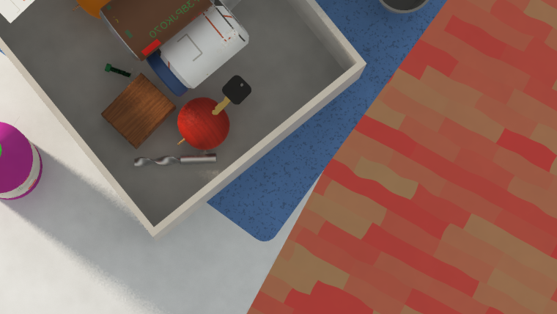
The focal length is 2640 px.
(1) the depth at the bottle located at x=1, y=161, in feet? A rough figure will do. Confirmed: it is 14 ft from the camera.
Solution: 14
